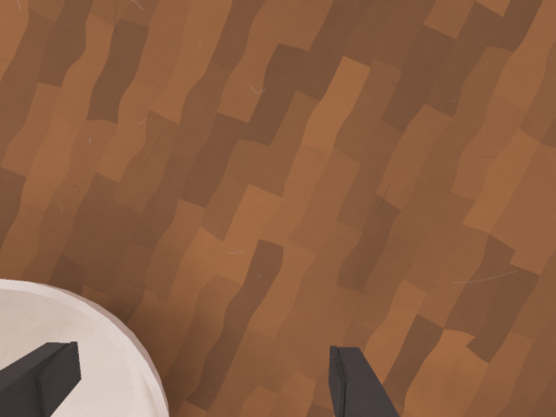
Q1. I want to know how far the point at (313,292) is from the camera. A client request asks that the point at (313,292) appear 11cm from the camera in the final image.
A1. about 13.3cm

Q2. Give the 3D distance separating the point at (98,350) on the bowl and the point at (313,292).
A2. about 8.5cm

